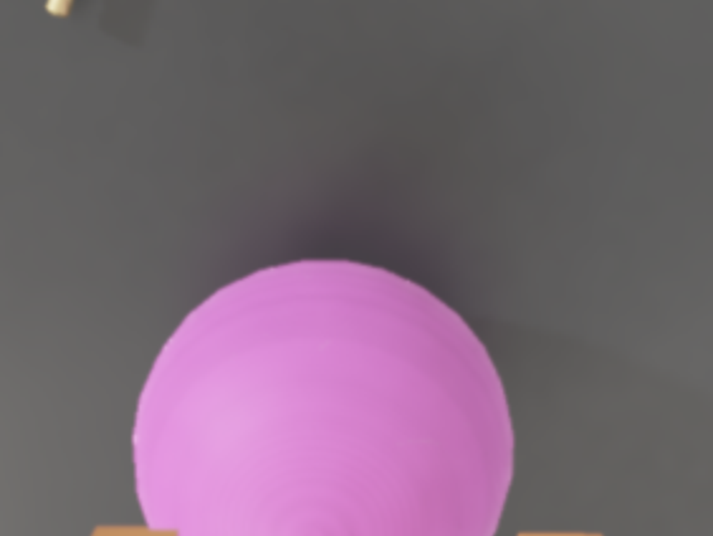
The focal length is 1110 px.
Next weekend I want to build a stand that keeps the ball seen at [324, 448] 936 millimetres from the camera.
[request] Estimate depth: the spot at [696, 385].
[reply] 194 millimetres
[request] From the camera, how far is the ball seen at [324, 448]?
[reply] 140 millimetres
